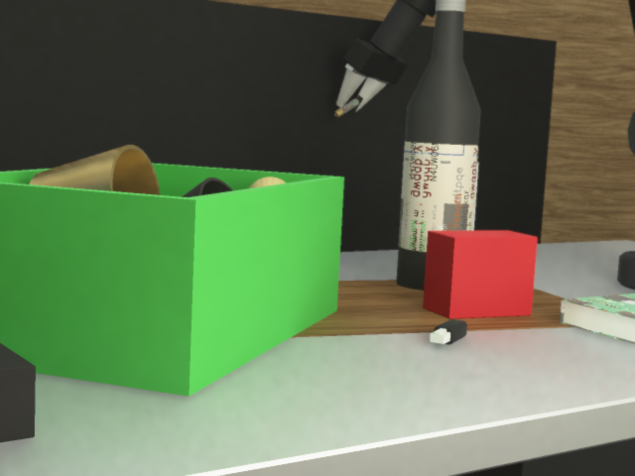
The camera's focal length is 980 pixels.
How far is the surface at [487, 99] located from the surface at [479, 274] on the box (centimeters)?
80.5
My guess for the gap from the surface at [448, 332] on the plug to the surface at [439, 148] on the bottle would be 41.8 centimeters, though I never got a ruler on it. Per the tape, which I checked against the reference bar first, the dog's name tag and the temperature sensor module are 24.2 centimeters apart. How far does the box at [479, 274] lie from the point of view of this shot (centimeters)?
87.3
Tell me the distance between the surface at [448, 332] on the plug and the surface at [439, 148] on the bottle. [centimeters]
27.1
